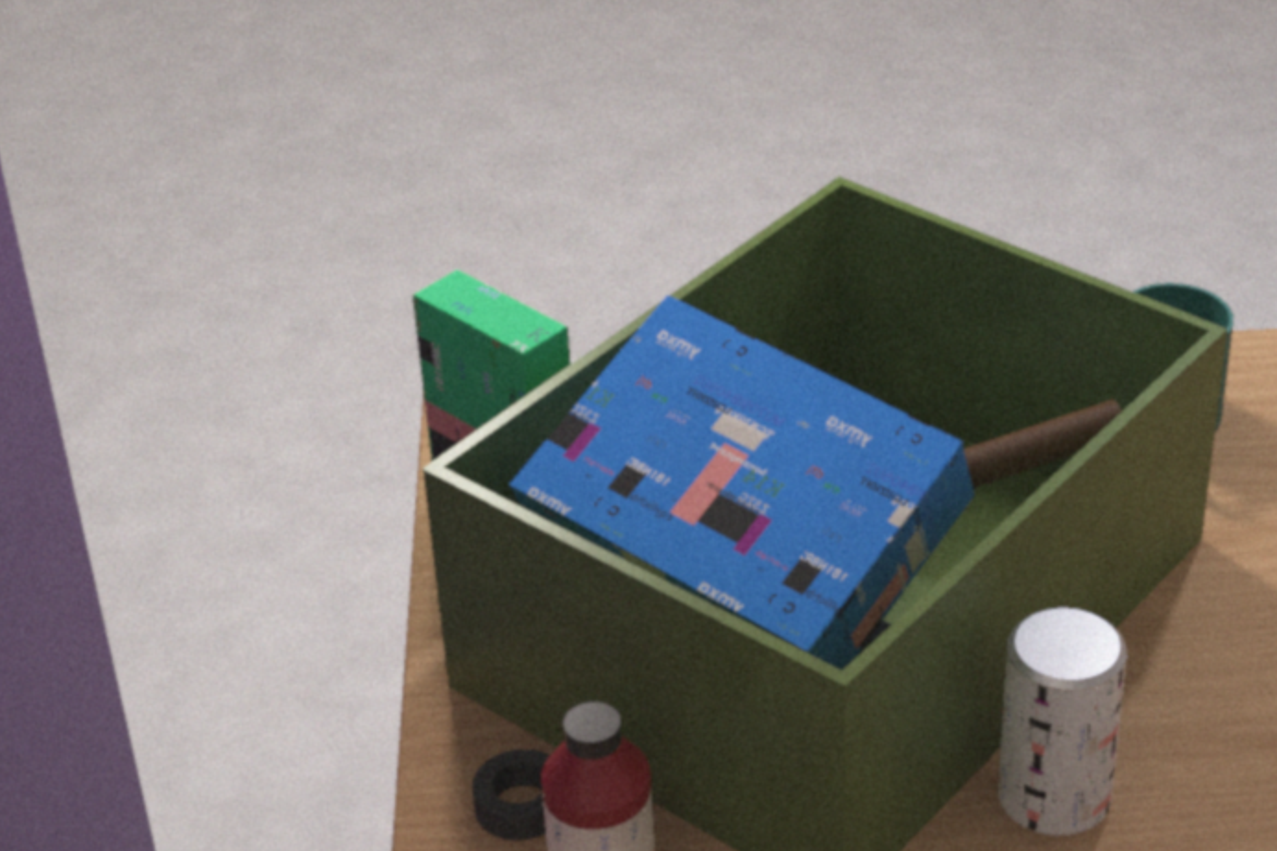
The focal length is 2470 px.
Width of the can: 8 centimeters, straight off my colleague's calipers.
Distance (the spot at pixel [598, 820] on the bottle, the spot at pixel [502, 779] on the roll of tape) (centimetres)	17
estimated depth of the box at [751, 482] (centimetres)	173
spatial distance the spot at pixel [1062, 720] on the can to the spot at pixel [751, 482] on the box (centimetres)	27
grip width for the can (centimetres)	8
